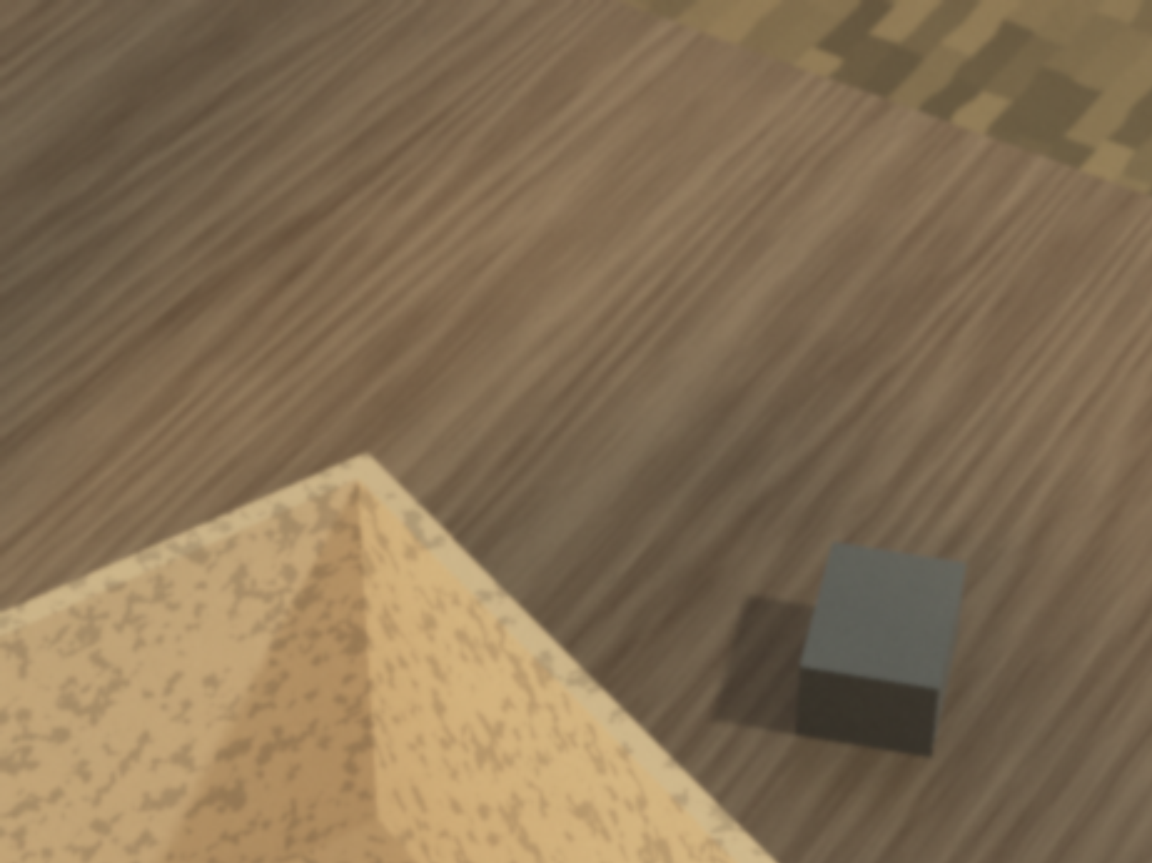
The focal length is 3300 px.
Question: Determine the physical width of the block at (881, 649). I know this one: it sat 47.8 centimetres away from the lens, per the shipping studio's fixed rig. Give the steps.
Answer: Distance from the camera ≈ 47.8 cm (given)
Endpoints: (807, 637), (950, 660)
Apparent size = √((950 − 807)² + (660 − 637)²) = 145 px
Real size = distance from the camera × apparent size / focal length = 47.8 × 145 / 3300 = 2.1 cm
